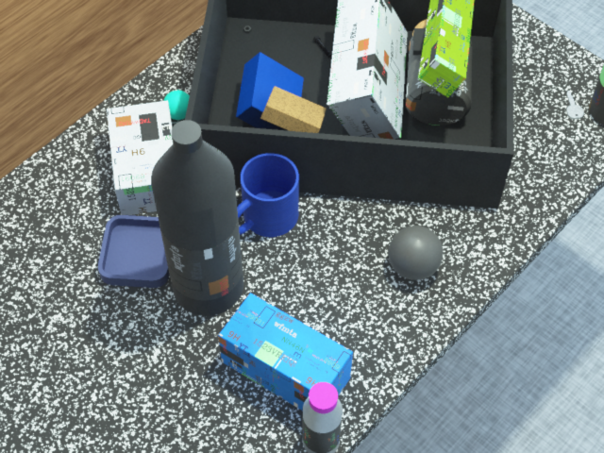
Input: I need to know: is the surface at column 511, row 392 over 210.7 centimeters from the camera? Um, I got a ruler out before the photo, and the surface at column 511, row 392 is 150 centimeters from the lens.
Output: no
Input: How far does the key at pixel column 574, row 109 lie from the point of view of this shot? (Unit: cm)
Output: 112.7
